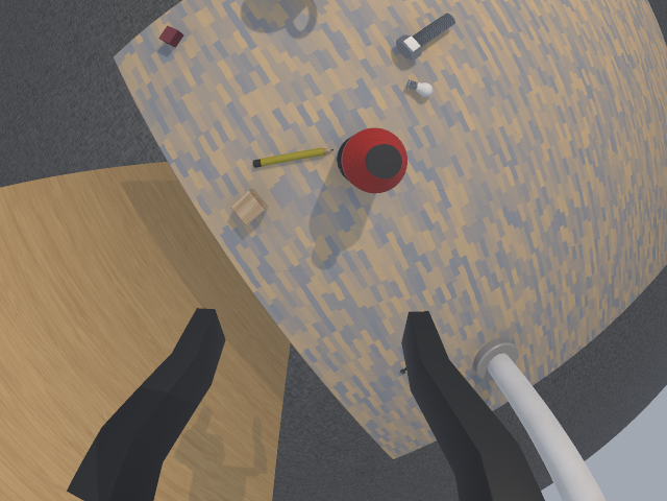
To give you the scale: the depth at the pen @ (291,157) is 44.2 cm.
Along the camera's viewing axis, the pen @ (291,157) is 44.2 cm out.
